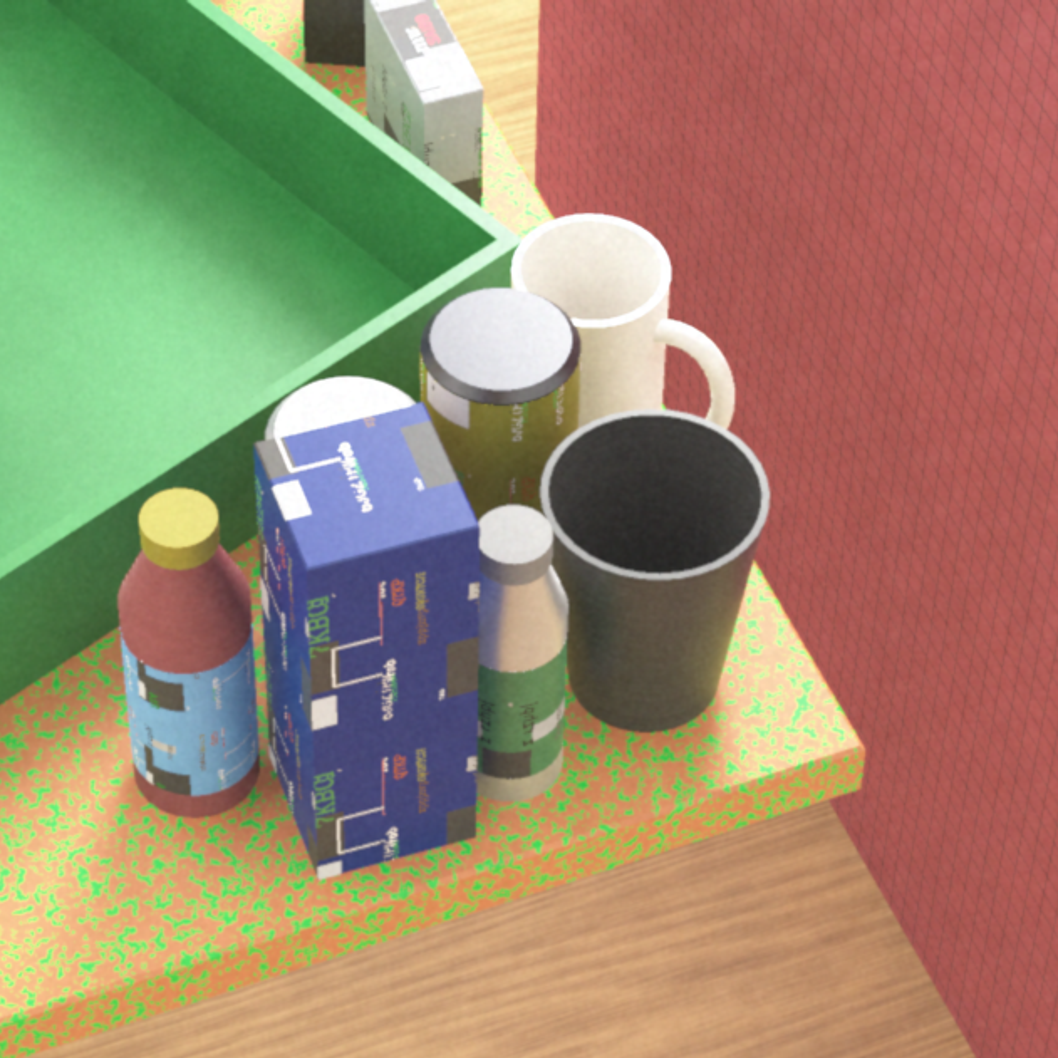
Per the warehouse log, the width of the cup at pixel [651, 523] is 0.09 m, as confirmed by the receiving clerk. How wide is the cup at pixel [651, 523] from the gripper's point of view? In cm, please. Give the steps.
Physical size ≈ 9.0 cm (from the question)
So the width is 9.0 cm.
